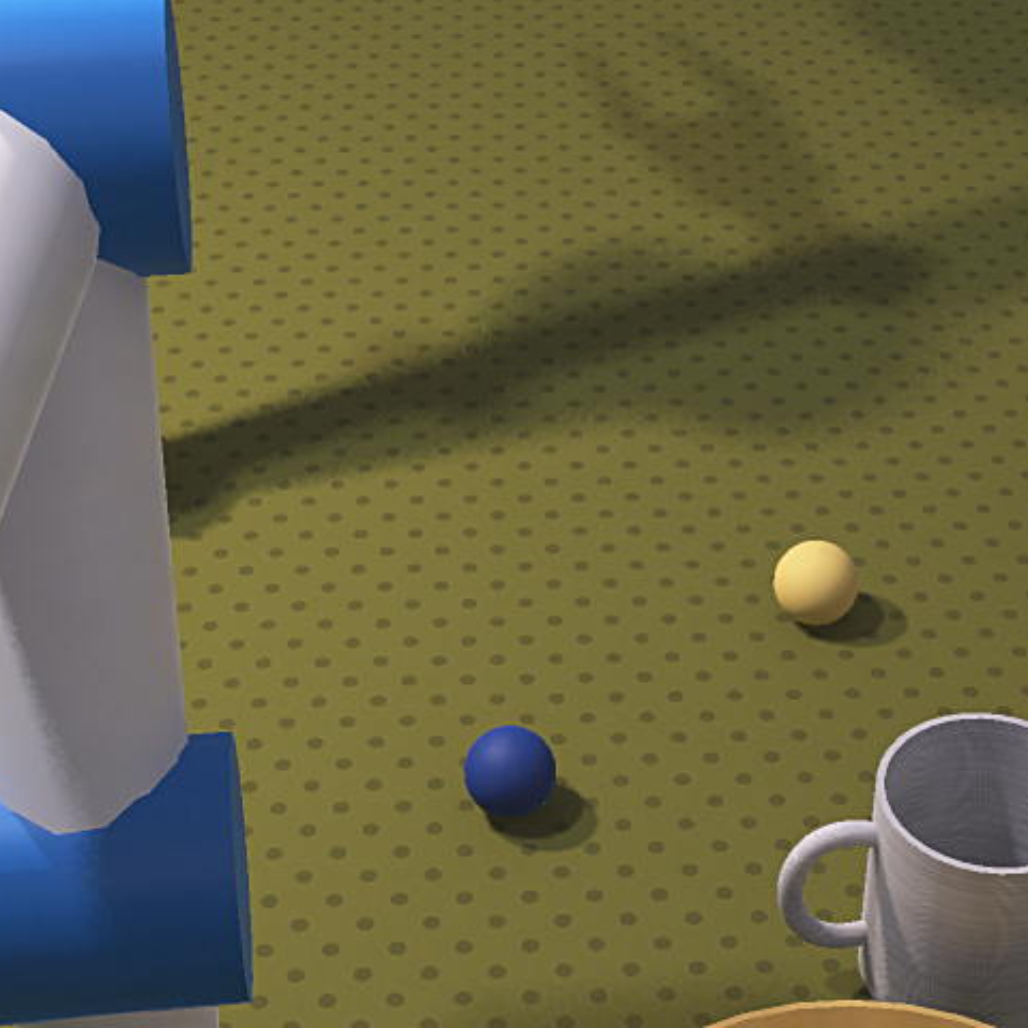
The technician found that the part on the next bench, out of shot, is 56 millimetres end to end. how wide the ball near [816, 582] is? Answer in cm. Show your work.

Distance ≈ 114.2 cm
Edges: (775, 582), (857, 582)
Apparent span = 857 − 775 = 82 px
Focal length ≈ 2450 px
Actual span = distance × apparent span ÷ focal length = 114.2 × 82 ÷ 2450 = 3.8 cm
